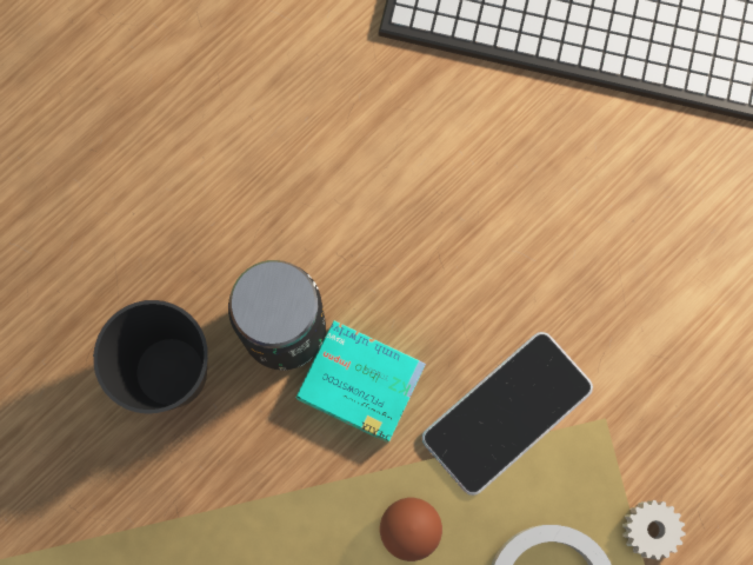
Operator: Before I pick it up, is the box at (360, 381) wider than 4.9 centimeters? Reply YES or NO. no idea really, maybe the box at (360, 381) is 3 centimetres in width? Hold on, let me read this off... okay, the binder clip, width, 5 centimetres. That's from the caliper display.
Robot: YES.
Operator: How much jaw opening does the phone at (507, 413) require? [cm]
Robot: About 6.7 centimeters.
